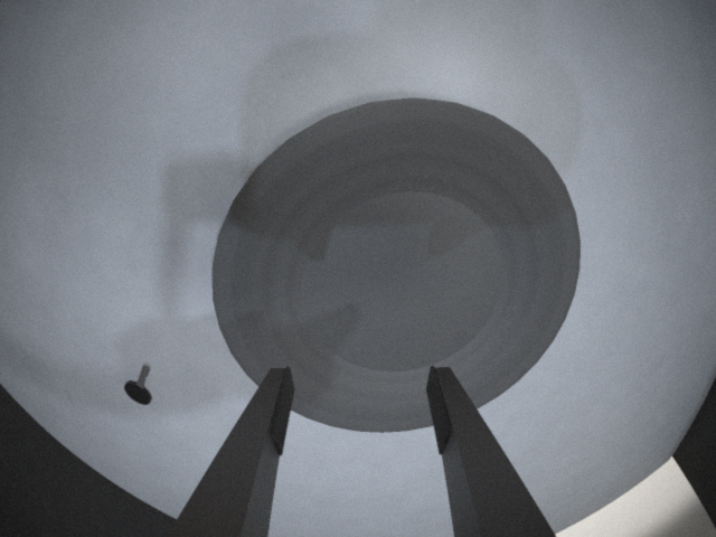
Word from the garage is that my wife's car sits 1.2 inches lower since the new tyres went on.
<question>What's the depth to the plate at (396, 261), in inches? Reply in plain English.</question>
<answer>The plate at (396, 261) sits 6.6 inches from the camera.</answer>
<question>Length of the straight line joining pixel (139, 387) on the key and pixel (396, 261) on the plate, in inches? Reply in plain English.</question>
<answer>Taking depth into account, pixel (139, 387) on the key and pixel (396, 261) on the plate are 9 inches apart.</answer>
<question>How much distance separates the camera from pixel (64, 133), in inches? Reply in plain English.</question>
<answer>The camera sees pixel (64, 133) at a depth of 4.8 inches.</answer>
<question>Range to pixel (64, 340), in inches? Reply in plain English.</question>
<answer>The depth of pixel (64, 340) is 7.4 inches.</answer>
